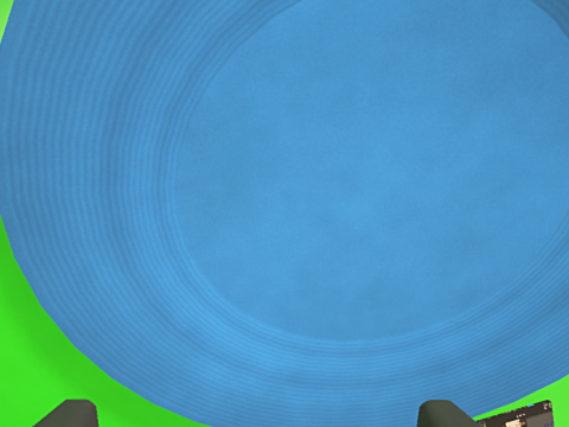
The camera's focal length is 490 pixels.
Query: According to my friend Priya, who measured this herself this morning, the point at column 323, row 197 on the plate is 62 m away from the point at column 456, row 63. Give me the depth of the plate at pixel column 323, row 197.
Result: ~181 mm
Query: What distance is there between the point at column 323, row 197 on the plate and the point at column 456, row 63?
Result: It looks closer to 62 mm, so I'd double-check that 62 m.
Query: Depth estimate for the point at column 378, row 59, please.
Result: ~156 mm
